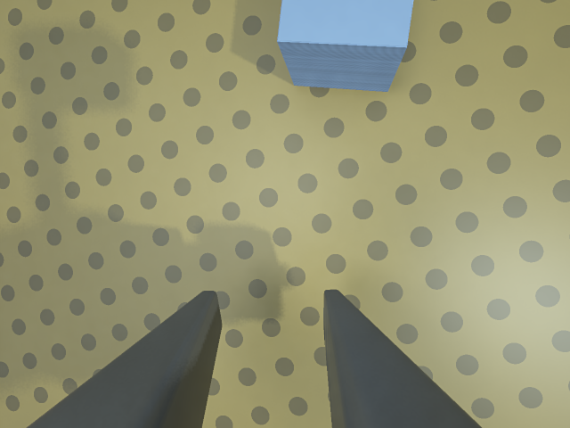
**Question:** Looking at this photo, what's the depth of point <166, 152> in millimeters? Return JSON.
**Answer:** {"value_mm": 171}

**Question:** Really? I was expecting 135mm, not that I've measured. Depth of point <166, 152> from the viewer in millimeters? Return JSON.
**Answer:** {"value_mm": 171}

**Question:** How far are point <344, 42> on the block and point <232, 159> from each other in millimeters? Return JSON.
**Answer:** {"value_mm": 78}

